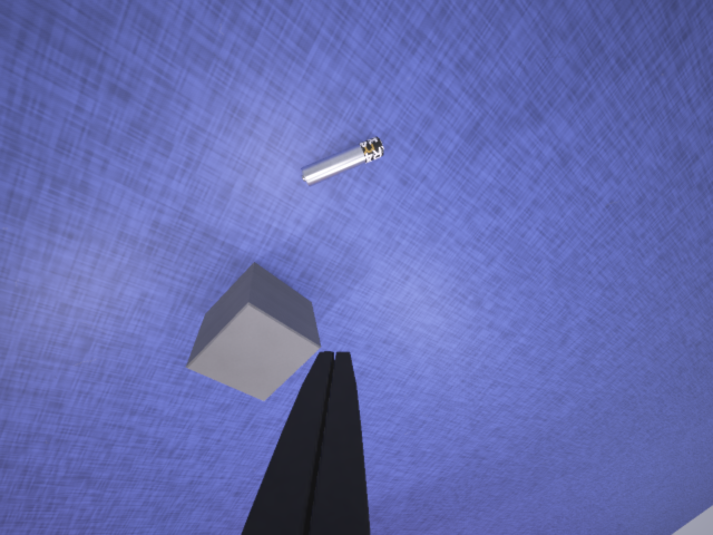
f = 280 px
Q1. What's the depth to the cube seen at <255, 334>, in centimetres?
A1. 13.7

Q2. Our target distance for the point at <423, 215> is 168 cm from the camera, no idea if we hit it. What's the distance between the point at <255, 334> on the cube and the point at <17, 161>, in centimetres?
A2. 12.6

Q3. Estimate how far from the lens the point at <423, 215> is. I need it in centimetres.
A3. 18.4

